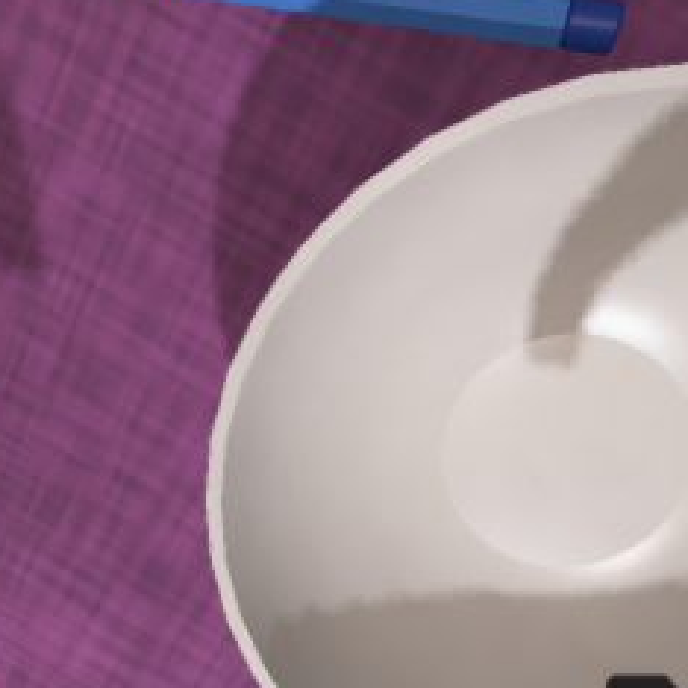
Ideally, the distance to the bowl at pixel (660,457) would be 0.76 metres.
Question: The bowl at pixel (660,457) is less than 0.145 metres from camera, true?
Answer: No

